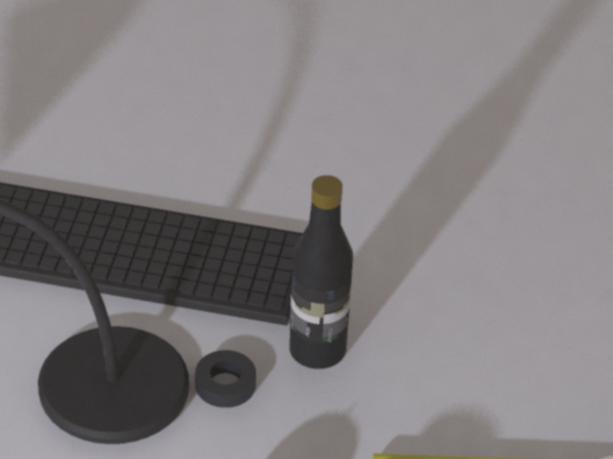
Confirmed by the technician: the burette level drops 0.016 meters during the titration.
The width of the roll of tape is 0.06 meters.
